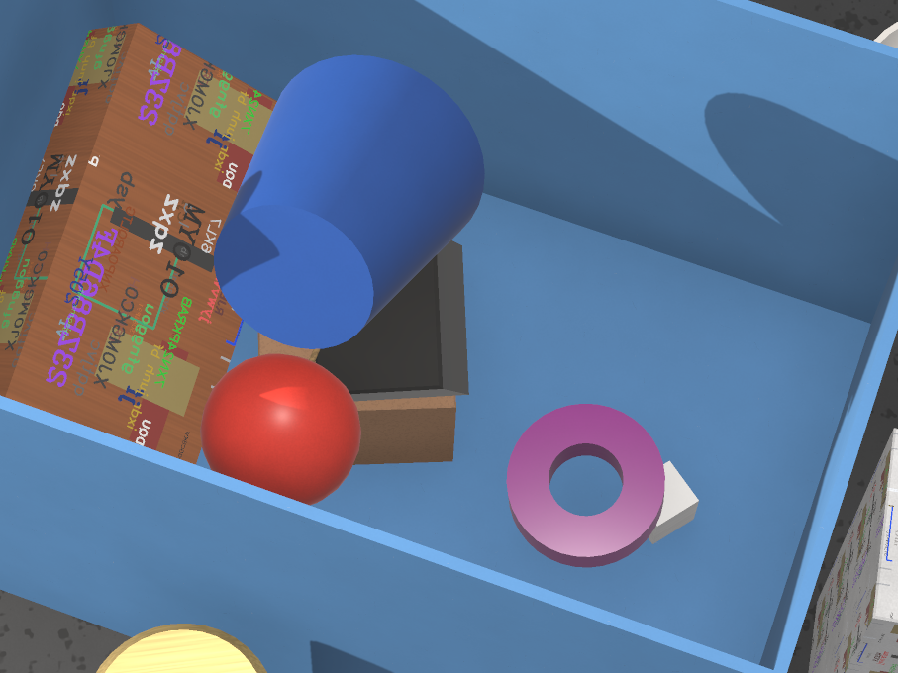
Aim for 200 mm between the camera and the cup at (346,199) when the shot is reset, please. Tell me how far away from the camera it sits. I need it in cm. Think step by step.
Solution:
Real span ≈ 8.1 cm
Edges: (265, 127), (414, 276)
Span in pixels = √((414 − 265)² + (276 − 127)²) = 211 px
Focal length ≈ 2610 px
Distance from the camera = focal length × real span / span in pixels = 2610 × 8.1 / 211 = 100.2 cm
